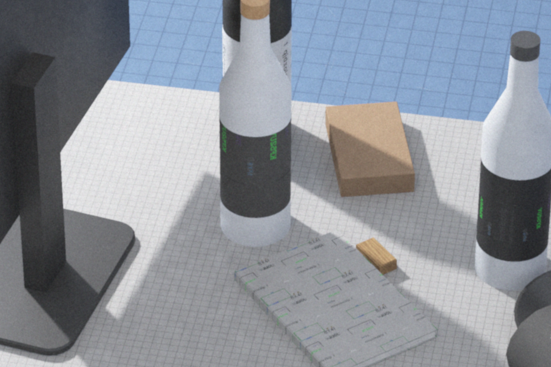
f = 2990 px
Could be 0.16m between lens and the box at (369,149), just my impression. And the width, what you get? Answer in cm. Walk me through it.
Depth ~ 330.0 cm
Edge pixels: (331, 151), (407, 146)
Size in pixels = sqrt((407 - 331)**2 + (151 - 146)**2) = 76 px
Physical size = depth * size in pixels / focal length = 330.0 * 76 / 2990 = 8.4 cm
